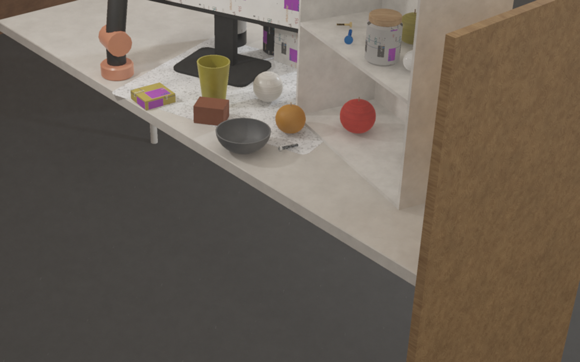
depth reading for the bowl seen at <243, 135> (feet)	7.1
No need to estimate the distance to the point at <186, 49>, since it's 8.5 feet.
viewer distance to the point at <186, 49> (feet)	8.5
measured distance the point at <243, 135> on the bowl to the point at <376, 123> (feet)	1
